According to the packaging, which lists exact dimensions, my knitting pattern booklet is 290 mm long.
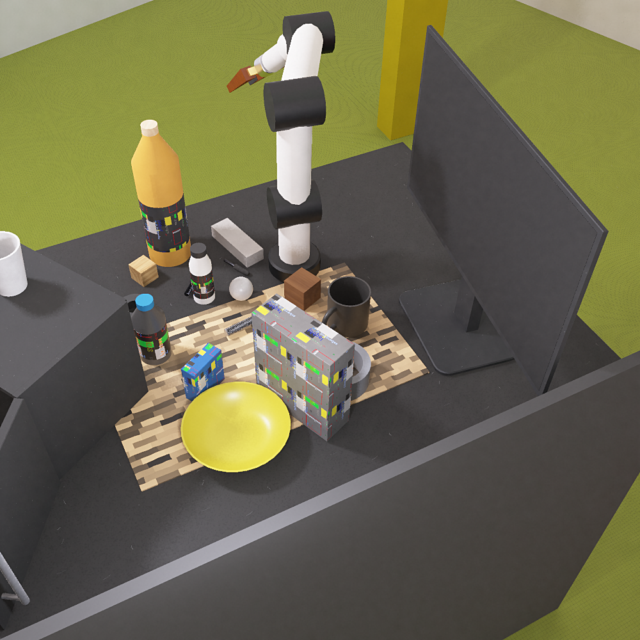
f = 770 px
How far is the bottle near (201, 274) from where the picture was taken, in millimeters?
Its depth is about 1461 mm.
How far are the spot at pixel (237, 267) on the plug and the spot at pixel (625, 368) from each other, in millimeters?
roughly 780 mm
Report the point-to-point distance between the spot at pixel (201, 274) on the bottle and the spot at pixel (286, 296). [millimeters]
That's roughly 173 mm.
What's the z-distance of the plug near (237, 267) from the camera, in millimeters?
The depth is 1578 mm.
